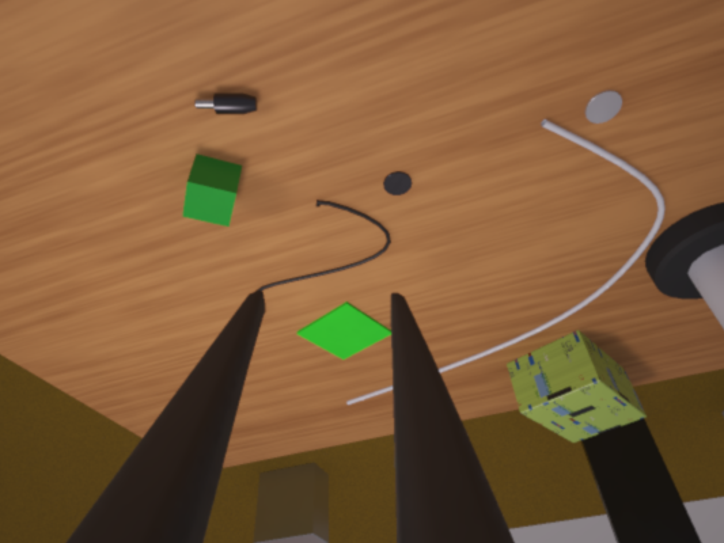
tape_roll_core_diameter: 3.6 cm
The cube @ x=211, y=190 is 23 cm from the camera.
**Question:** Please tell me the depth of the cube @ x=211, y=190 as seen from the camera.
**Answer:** 23 cm

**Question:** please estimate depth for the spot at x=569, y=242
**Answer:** 29.8 cm

